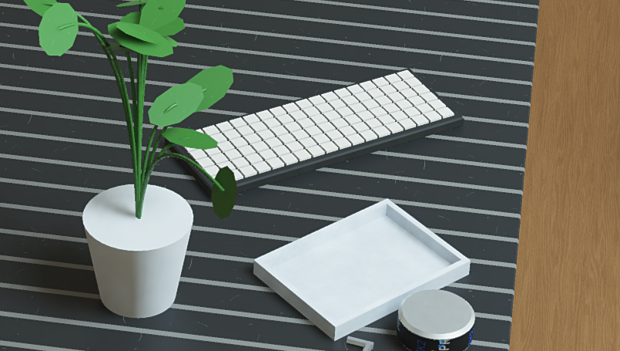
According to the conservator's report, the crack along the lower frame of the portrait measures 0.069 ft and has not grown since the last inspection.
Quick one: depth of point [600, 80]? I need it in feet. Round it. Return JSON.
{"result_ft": 15}

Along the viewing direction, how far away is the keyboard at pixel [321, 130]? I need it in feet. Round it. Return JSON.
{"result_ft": 9}

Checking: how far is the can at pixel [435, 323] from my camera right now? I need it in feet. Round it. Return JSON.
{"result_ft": 8}

